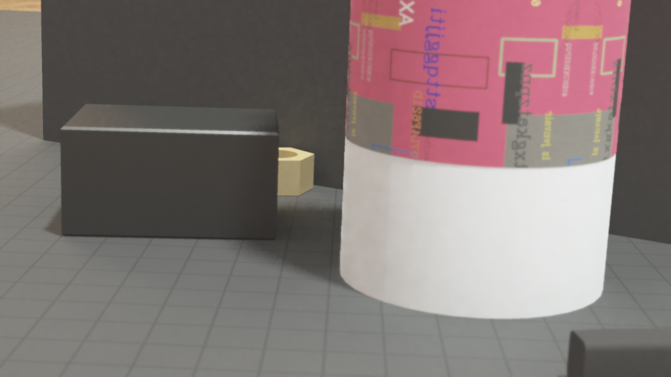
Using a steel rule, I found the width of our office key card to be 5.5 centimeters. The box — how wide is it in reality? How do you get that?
Depth ≈ 35.1 cm
Endpoints: (61, 169), (278, 174)
Size in pixels = √((278 − 61)² + (174 − 169)²) = 217 px
Focal length ≈ 1130 px
Actual size = depth × size in pixels ÷ focal length = 35.1 × 217 ÷ 1130 = 6.7 cm
